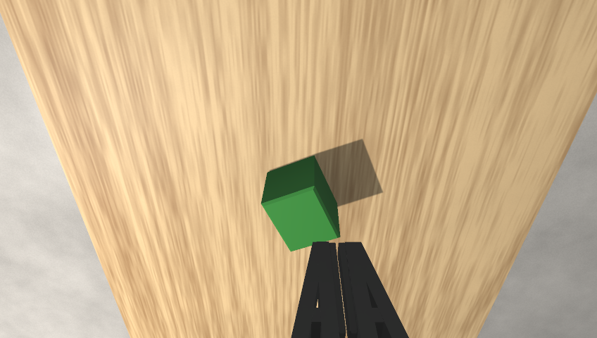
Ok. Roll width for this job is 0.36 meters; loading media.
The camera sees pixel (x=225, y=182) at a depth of 0.22 meters.
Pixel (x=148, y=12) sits 0.17 meters from the camera.
